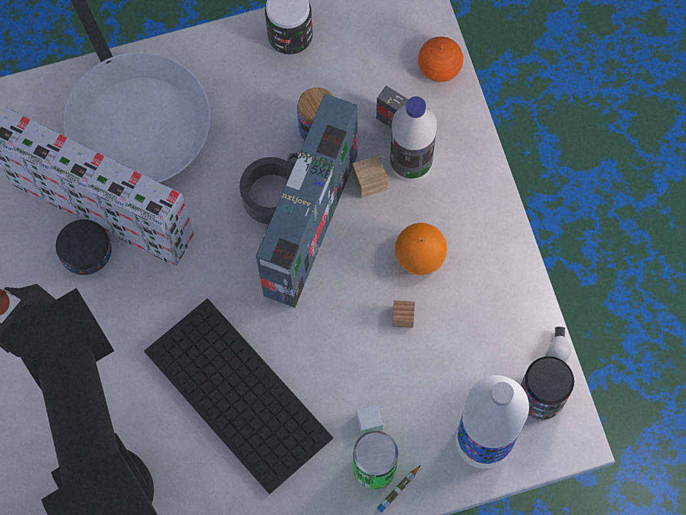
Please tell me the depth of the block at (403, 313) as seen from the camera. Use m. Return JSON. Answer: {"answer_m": 2.33}
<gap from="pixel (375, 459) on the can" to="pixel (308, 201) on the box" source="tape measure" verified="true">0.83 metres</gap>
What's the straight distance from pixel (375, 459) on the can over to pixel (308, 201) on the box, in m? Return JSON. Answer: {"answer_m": 0.83}
